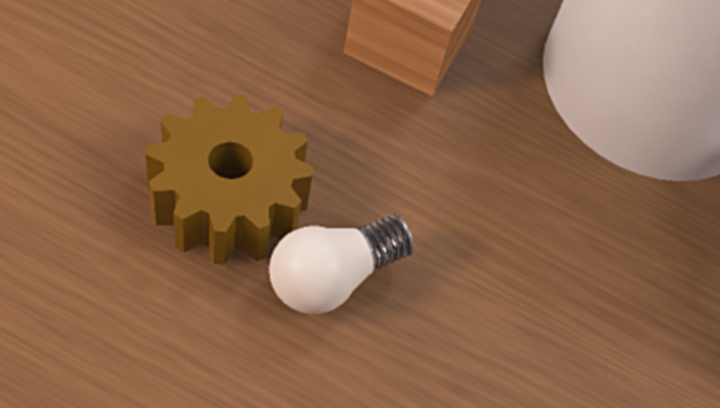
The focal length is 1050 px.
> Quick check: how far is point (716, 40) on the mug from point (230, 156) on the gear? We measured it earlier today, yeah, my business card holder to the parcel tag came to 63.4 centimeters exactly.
Roughly 14.7 centimeters.
